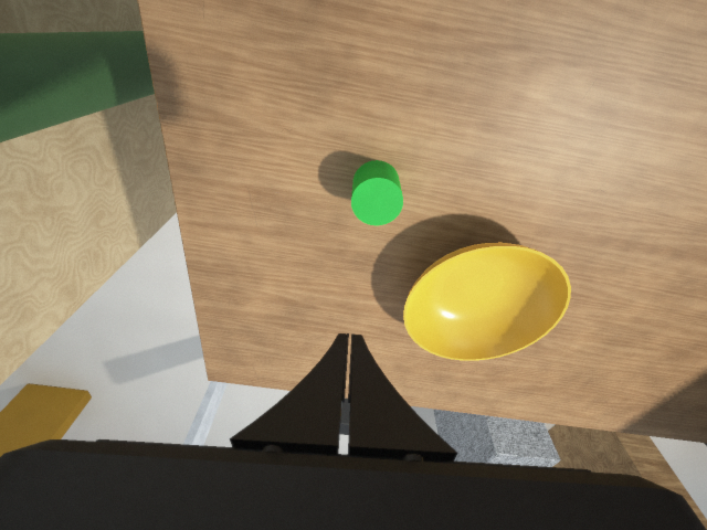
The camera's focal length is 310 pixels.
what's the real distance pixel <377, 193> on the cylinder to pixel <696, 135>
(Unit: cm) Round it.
about 29 cm

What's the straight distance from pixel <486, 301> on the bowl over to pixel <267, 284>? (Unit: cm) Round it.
about 28 cm

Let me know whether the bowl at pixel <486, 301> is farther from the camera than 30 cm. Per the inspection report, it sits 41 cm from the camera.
yes

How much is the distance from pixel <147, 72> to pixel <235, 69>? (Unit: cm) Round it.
about 34 cm

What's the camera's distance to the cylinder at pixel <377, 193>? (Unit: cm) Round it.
about 28 cm

